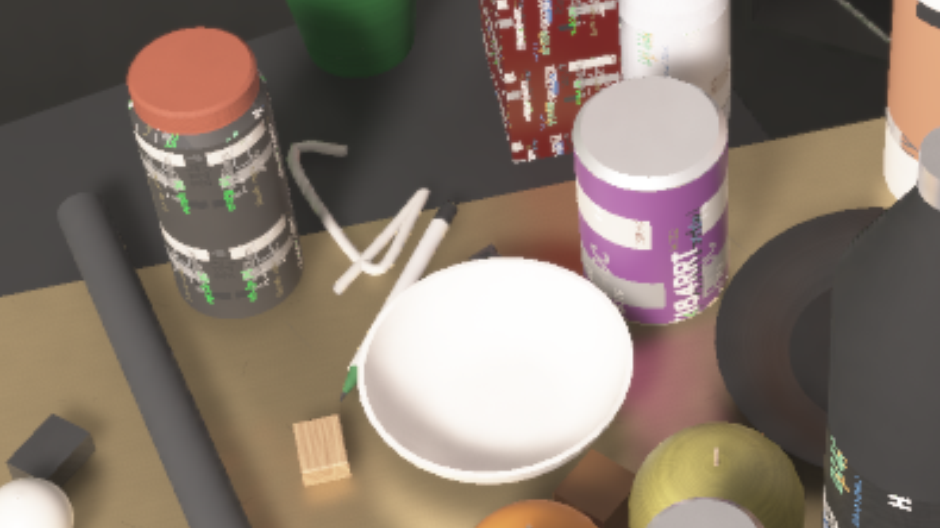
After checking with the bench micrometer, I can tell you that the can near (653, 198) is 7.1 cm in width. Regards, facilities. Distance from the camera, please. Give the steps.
Actual size ≈ 7.1 cm (from the question)
Endpoints: (579, 200), (727, 200)
Apparent size = 727 − 579 = 148 px
Focal length ≈ 2360 px
Distance from the camera = focal length × actual size / apparent size = 2360 × 7.1 / 148 = 113.2 cm
